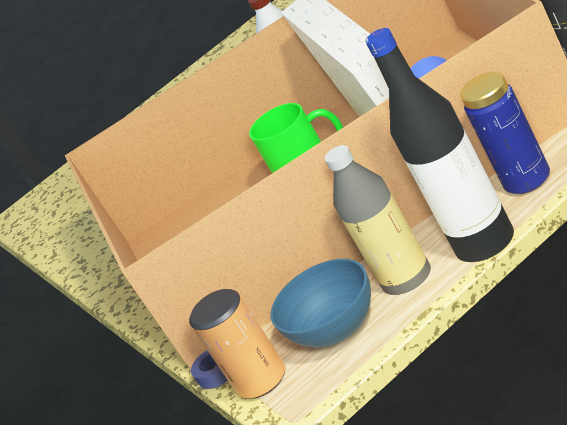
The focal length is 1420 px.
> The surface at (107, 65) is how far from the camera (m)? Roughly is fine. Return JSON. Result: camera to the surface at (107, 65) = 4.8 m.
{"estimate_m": 4.8}
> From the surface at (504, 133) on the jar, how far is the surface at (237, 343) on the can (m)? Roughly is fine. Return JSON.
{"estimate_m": 0.4}
